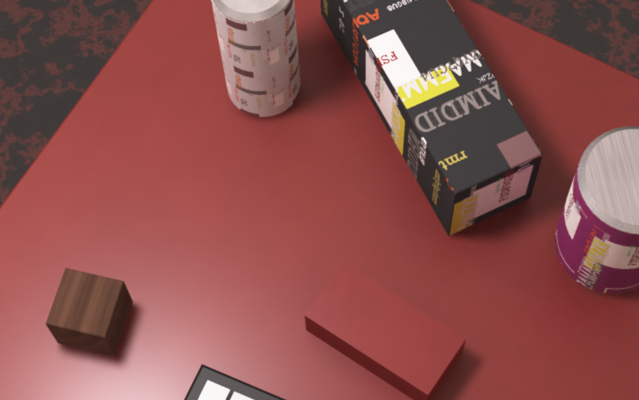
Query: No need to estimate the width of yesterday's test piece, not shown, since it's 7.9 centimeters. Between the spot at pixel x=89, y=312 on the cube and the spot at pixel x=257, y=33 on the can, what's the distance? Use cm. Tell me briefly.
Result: Approximately 20.8 cm.
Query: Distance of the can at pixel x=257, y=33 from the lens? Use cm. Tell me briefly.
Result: Maybe 84.6 cm.
